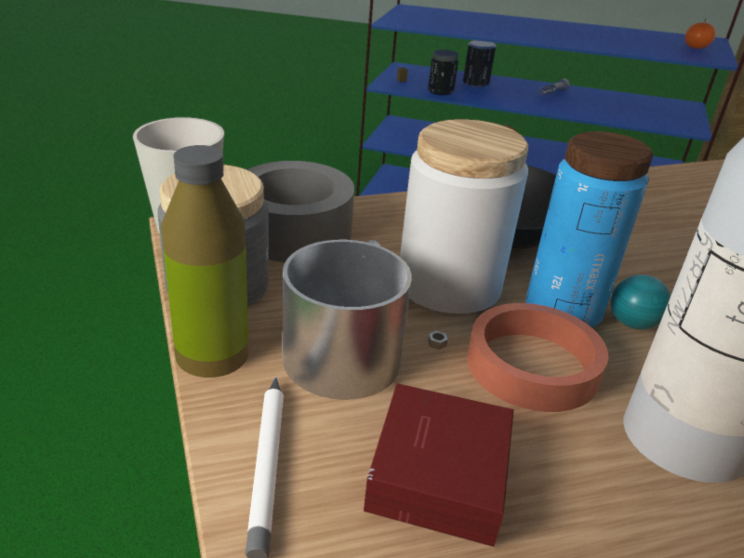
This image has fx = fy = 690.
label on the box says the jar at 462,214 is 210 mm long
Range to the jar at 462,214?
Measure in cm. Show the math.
True size ≈ 21.0 cm (given)
Opposite edges: (451, 314), (475, 120)
Size in pixels = √((475 - 451)² + (314 - 120)²) = 195 px
Depth = focal length × true size / size in pixels = 690 × 21.0 / 195 = 74.3 cm
